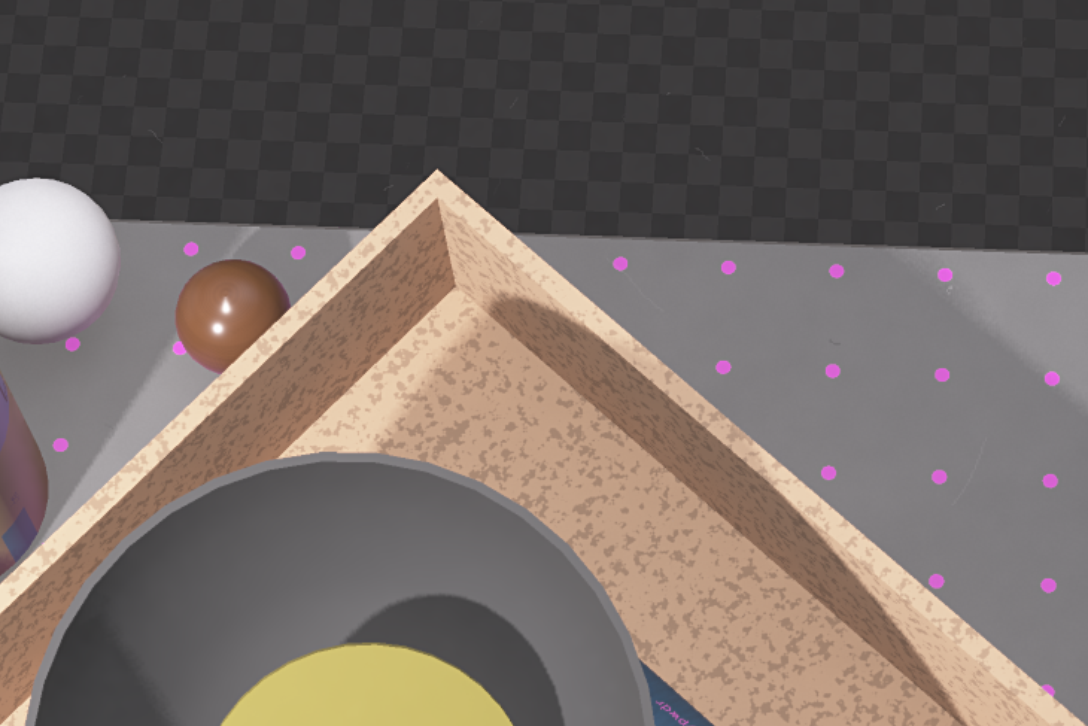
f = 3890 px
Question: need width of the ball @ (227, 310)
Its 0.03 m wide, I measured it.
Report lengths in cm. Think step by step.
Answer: Real size: about 3.0 cm (given)
So the width is 3.0 cm.
